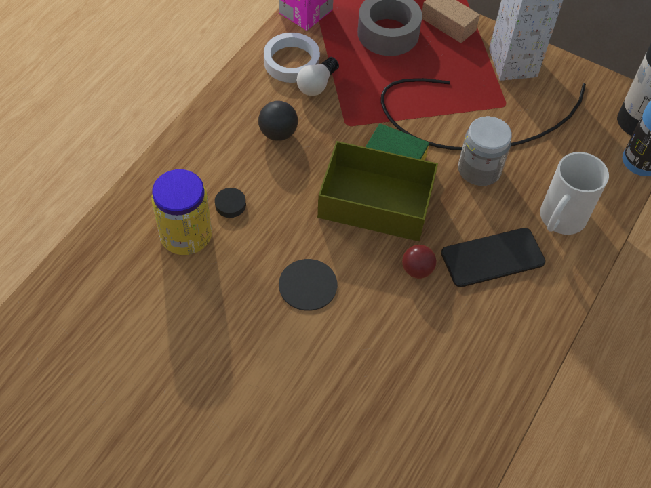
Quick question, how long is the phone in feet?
0.5 ft
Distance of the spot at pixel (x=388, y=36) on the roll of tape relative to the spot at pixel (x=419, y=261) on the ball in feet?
1.5 ft
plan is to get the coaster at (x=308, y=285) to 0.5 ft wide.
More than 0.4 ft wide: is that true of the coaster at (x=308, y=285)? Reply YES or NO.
NO
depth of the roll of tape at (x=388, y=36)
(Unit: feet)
5.2 ft
